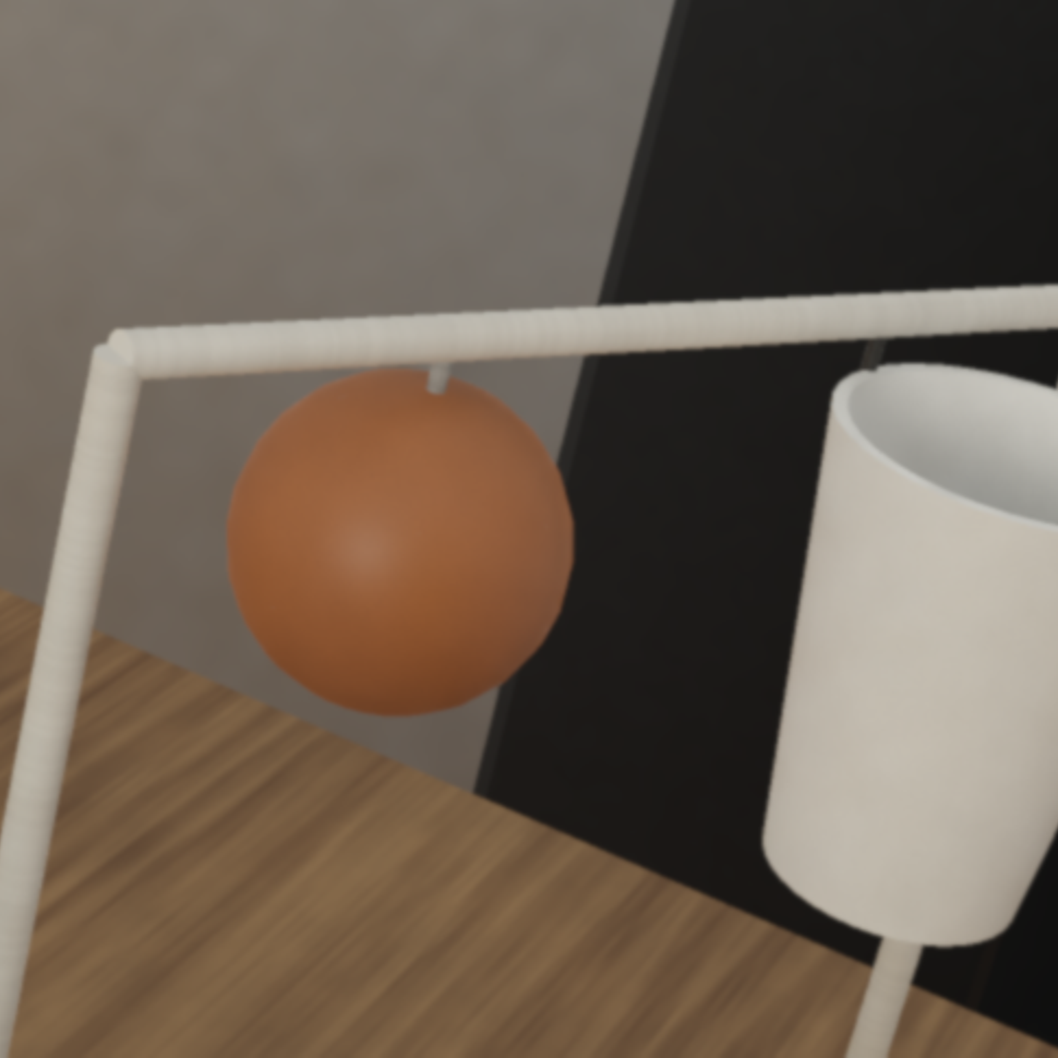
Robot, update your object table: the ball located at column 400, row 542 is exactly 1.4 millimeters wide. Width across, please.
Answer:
1.4 millimeters can't be right. It looks like about 64 millimeters.
